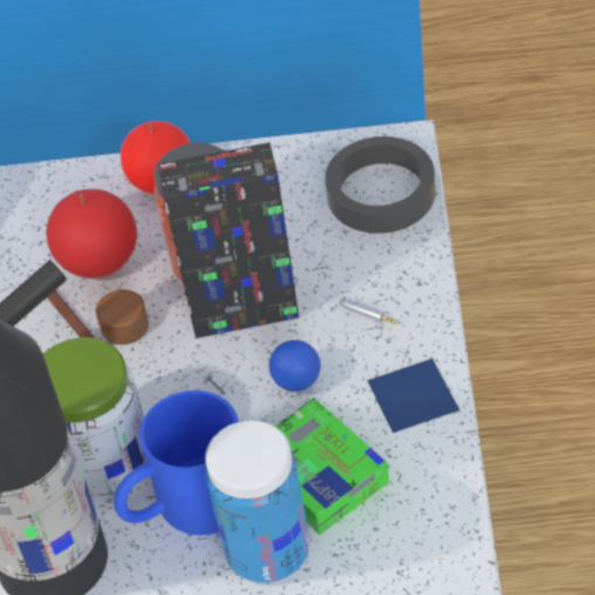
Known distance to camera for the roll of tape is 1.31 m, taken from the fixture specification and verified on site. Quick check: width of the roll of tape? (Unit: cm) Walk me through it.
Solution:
Distance from the camera = 131.0 cm (given)
Edge pixels: (326, 187), (434, 182)
Size in pixels = sqrt((434 - 326)^2 + (187 - 182)^2) = 108 px
Focal length: about 1730 px
Real size = distance from the camera * size in pixels / focal length = 131.0 * 108 / 1730 = 8.2 cm
